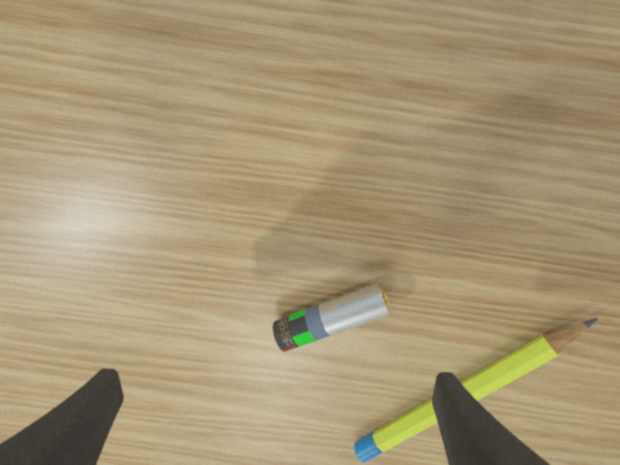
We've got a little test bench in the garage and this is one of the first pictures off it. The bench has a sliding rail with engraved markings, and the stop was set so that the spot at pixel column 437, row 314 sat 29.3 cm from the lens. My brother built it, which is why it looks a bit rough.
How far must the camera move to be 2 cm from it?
27.3 cm
